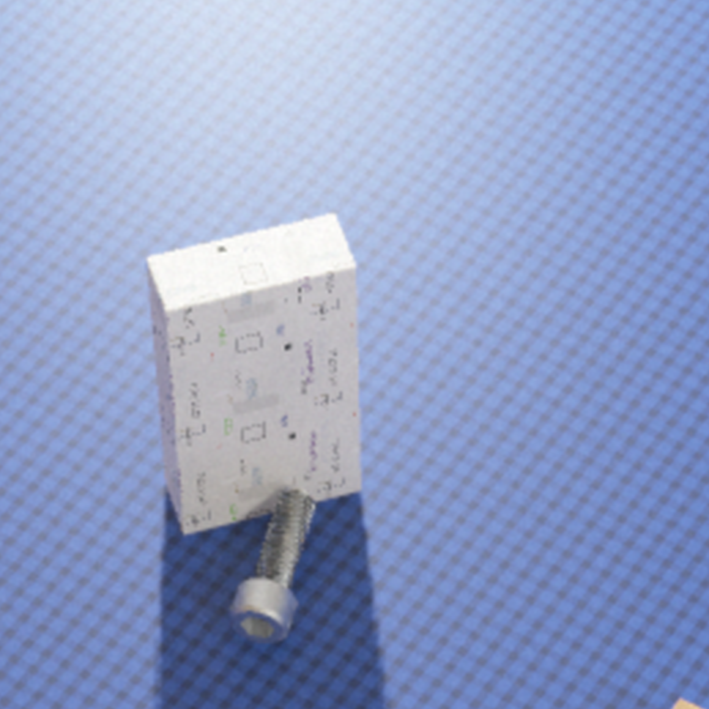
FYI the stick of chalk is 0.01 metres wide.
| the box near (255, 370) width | 0.1 metres |
